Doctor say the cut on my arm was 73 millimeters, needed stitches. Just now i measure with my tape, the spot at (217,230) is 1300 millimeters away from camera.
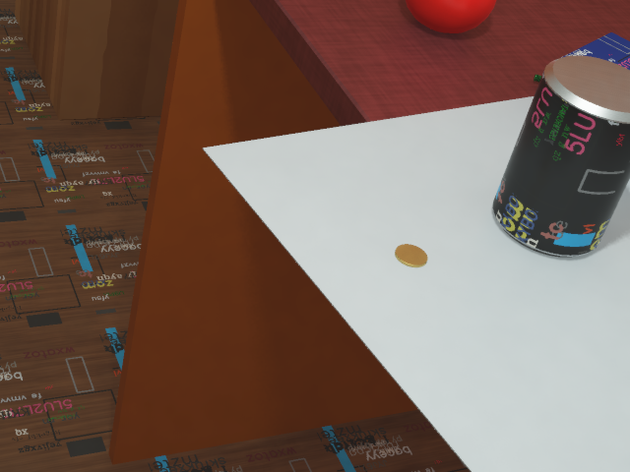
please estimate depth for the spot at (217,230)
1300 millimeters.
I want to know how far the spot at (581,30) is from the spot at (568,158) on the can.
~382 millimeters.
